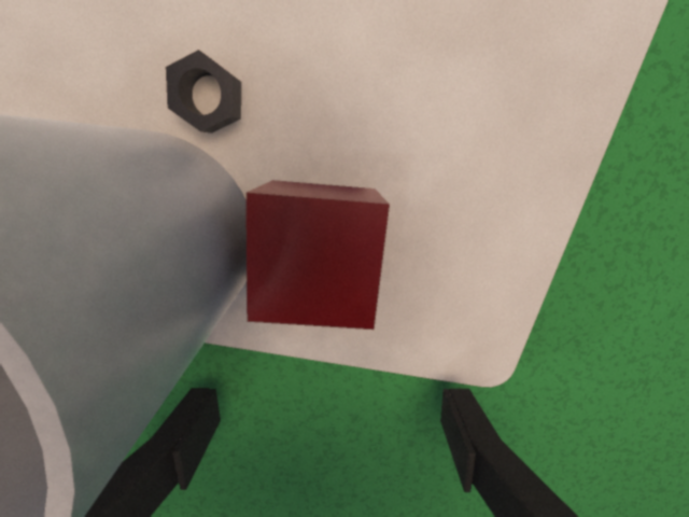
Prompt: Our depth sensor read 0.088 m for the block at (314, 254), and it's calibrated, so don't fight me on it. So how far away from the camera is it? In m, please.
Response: 0.088 m

